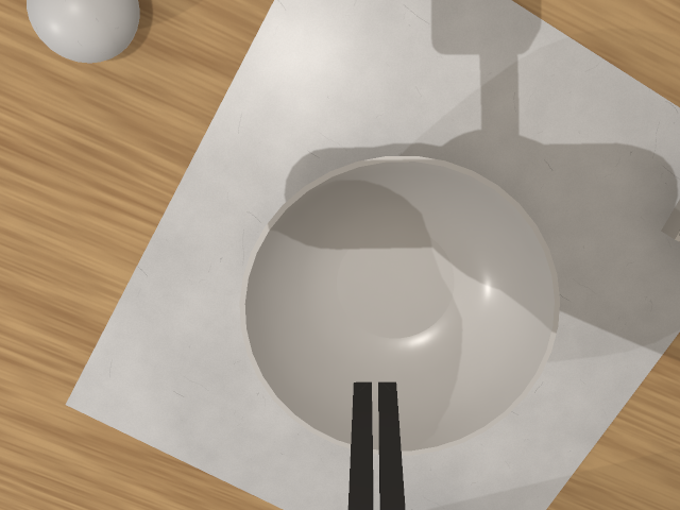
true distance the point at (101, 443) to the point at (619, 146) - 38.1 cm
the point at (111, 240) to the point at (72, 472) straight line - 16.7 cm
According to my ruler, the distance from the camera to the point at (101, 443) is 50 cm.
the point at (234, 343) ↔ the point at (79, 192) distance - 13.3 cm
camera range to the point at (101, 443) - 50 cm
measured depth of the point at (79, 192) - 45.1 cm
